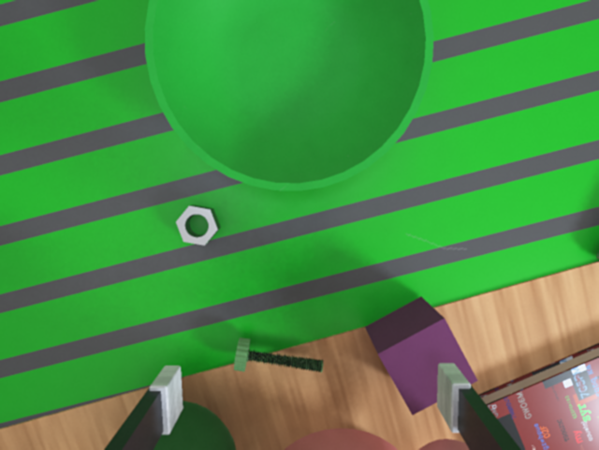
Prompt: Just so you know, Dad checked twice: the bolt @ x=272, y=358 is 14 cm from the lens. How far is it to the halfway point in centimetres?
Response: 7 cm.

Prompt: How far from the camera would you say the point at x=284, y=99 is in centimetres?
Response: 13 cm.

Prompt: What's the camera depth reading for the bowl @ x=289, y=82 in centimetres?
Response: 13 cm.

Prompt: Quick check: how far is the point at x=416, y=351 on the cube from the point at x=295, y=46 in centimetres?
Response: 10 cm.

